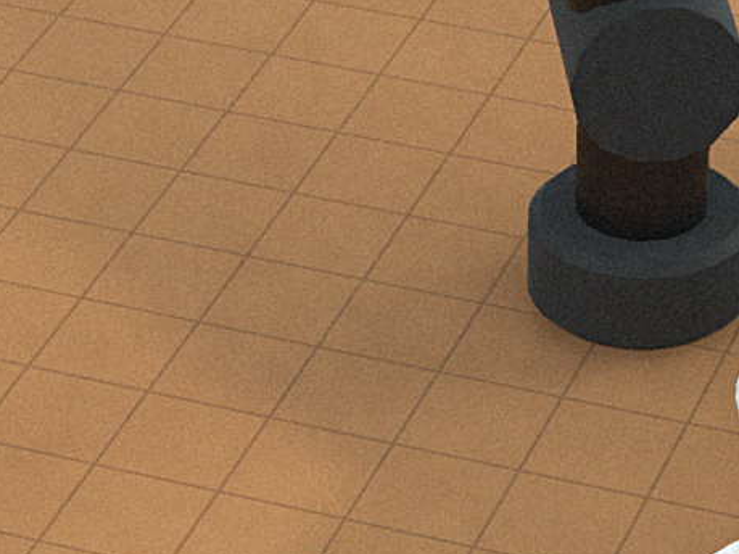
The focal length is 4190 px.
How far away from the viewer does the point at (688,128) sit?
1.33 m
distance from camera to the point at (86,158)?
1.48 m
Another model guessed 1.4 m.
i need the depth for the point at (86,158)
1.48 m
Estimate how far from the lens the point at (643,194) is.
1.36 m
